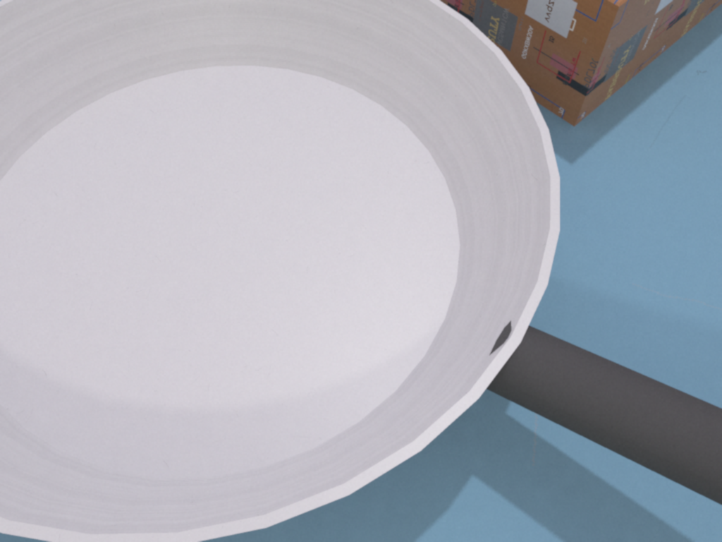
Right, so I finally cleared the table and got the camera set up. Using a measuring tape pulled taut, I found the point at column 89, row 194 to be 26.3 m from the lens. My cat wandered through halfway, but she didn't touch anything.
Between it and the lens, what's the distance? I think there's been a mix-up: it looks like 26.3 cm, not 26.3 m.
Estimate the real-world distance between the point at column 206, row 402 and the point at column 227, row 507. about 5.2 cm
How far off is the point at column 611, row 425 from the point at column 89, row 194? about 20.7 cm
